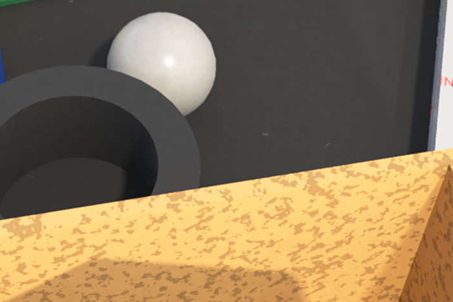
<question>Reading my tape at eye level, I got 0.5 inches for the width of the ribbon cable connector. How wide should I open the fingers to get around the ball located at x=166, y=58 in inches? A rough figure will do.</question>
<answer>2</answer>
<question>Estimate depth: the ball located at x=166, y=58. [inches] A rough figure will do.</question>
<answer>20</answer>
